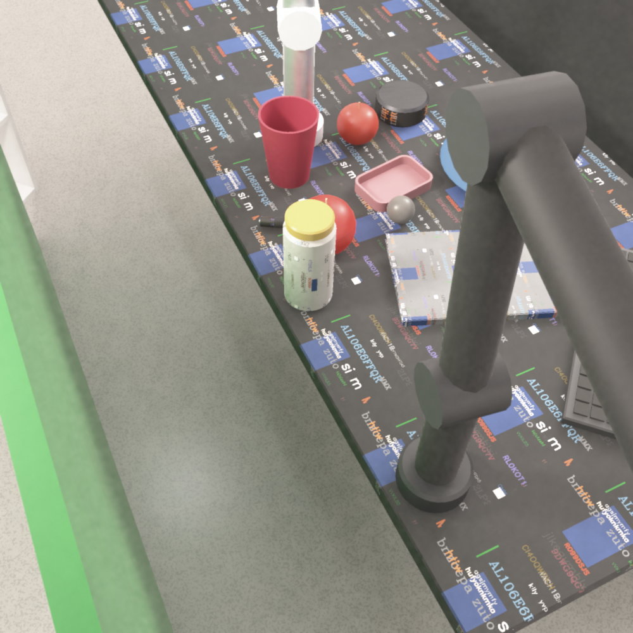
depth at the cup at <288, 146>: 40 inches
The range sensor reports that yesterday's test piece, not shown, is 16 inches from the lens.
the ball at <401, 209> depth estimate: 40 inches
